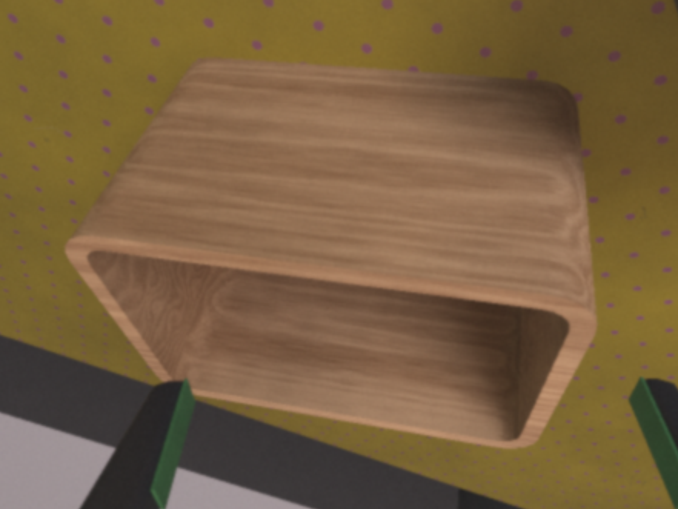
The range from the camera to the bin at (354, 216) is 11 centimeters.
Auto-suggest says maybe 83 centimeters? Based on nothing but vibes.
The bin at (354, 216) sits 11 centimeters from the camera.
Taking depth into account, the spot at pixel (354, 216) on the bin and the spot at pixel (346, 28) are 6 centimeters apart.
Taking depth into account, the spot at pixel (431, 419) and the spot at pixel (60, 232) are 18 centimeters apart.
